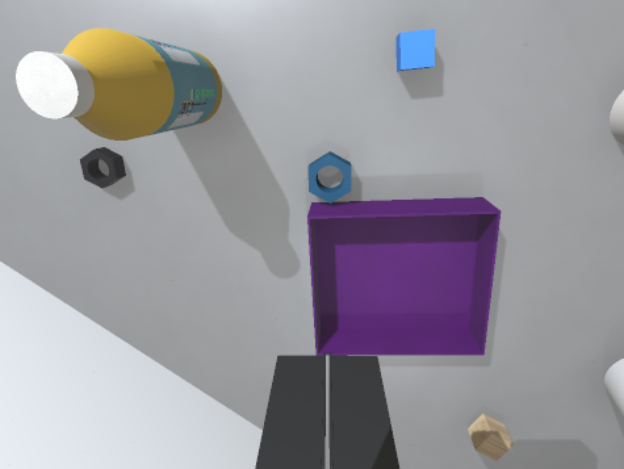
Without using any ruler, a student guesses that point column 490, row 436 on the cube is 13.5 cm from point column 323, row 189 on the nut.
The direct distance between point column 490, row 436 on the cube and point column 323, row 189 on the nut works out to 32.8 cm.
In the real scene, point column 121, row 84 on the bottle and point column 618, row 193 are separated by 41 cm, point to point.
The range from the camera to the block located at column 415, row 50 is 30 cm.
